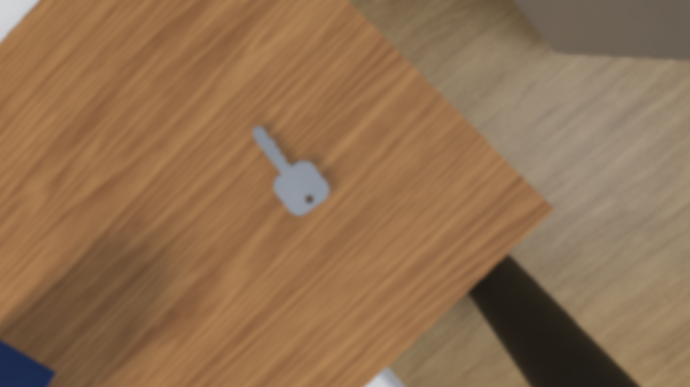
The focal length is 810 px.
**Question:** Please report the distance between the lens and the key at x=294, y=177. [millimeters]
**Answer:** 383 mm

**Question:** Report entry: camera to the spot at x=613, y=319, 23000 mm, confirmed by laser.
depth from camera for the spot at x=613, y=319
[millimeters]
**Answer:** About 1300 mm, going by the photo. Is 23000 mm a typo?

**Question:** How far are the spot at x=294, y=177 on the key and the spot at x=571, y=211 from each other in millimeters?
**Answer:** 955 mm

